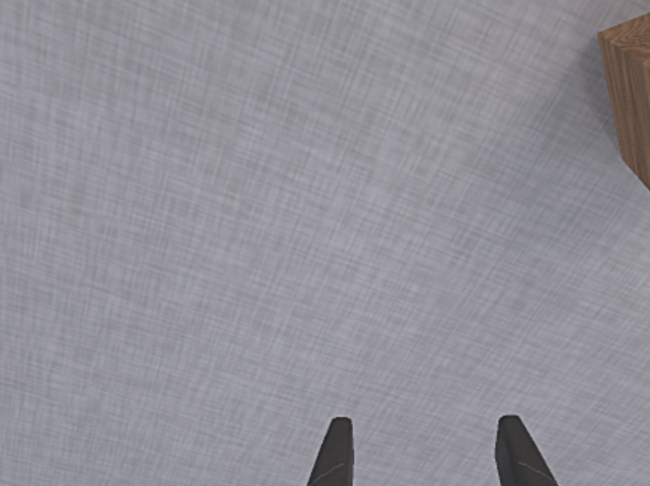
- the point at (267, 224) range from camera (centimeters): 20.8
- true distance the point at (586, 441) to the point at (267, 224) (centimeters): 17.6
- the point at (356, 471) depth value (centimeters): 27.5
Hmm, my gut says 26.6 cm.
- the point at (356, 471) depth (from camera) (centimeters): 27.5
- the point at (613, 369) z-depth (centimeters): 22.9
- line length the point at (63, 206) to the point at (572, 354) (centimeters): 20
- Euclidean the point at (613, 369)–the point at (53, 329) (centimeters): 22.8
